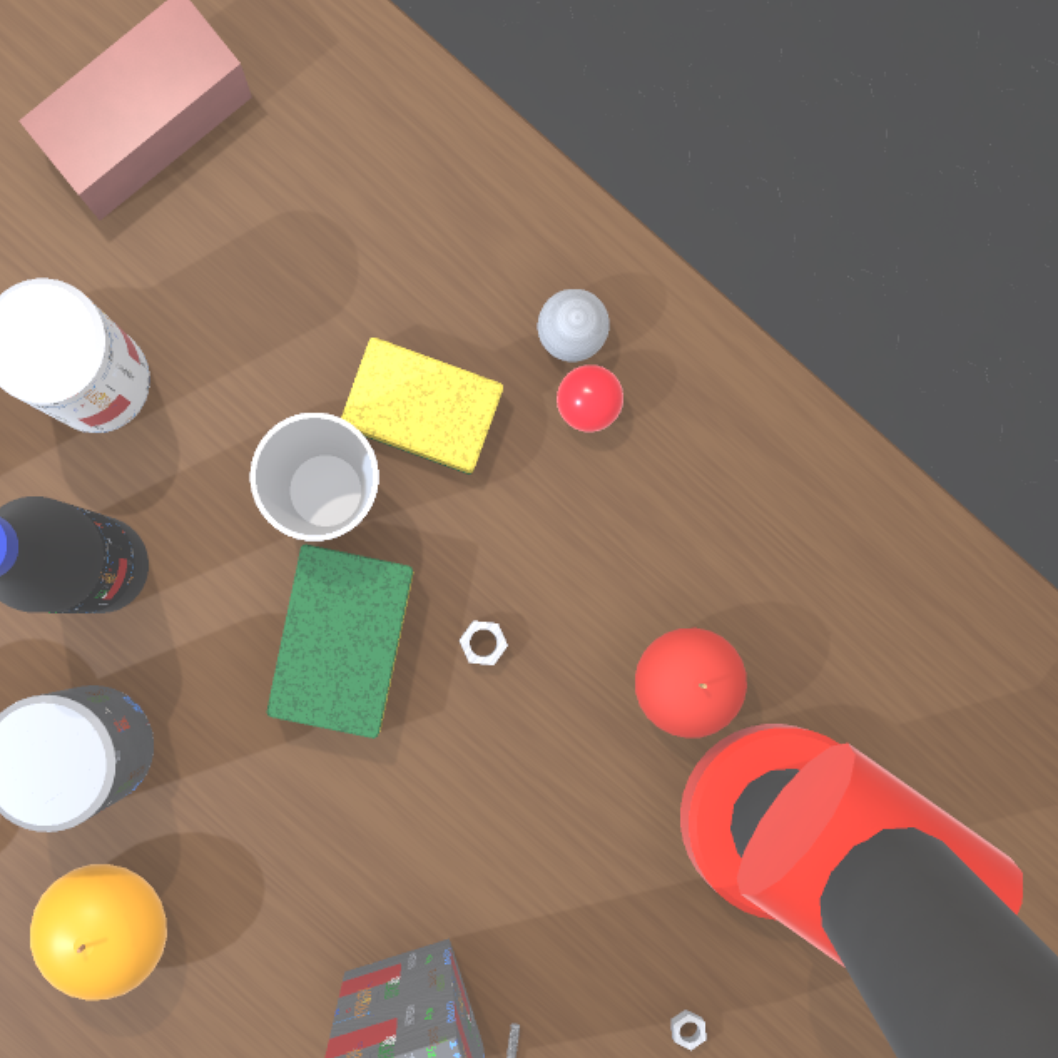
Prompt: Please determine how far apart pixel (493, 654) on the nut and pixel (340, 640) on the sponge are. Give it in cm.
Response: 9.5 centimeters

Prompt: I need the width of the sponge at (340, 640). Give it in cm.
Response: 6.7 centimeters

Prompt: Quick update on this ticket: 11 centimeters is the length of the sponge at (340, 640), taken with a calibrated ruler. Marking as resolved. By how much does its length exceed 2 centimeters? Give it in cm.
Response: 9 centimeters

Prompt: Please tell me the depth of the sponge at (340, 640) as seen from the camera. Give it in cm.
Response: 84.4 centimeters

